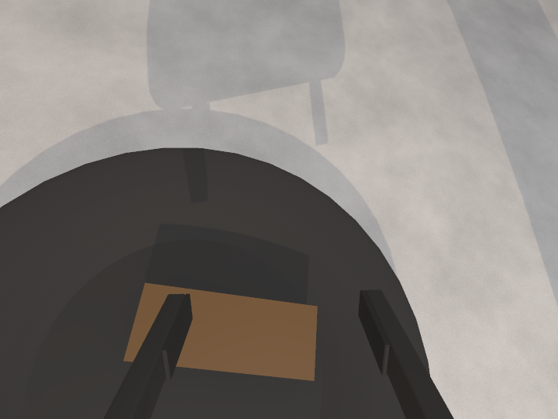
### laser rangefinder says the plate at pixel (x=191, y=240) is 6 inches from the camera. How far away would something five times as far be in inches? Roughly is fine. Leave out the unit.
30

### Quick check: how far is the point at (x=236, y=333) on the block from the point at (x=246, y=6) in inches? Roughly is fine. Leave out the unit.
9

